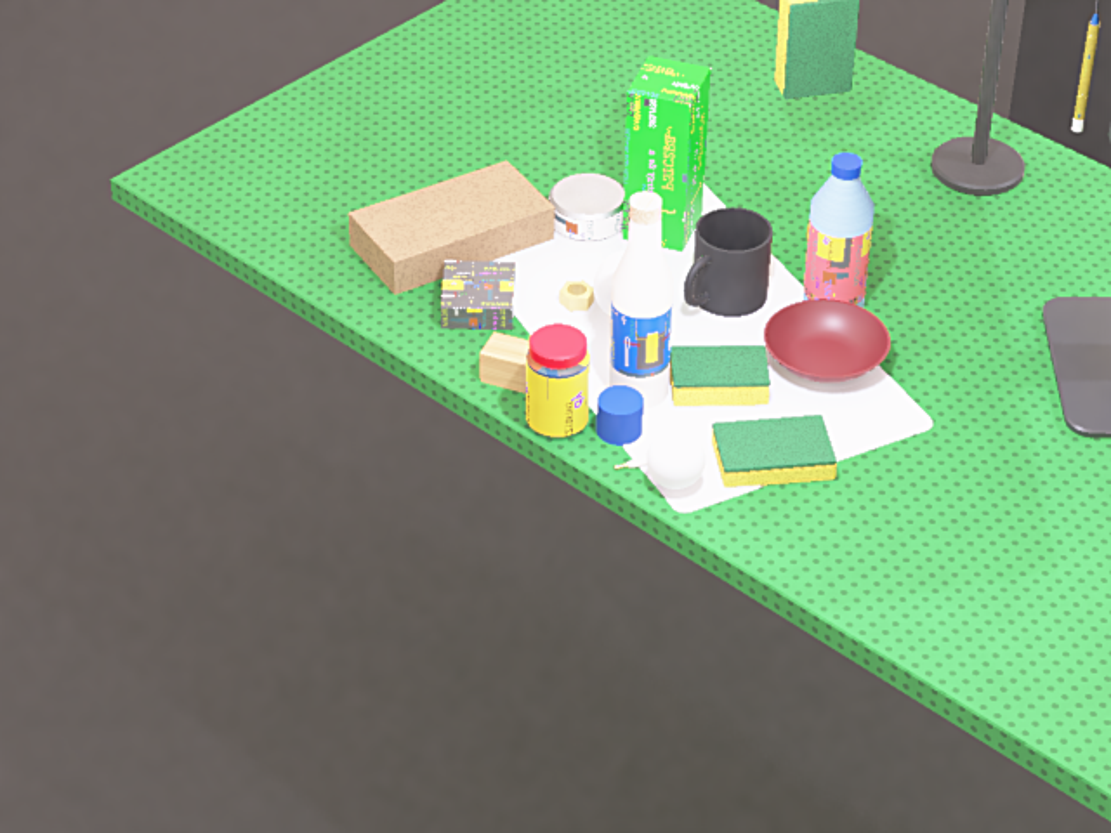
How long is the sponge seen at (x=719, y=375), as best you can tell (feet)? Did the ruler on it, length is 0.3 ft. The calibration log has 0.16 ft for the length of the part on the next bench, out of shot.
0.3 ft
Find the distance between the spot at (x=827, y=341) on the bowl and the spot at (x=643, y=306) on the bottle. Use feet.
0.8 ft
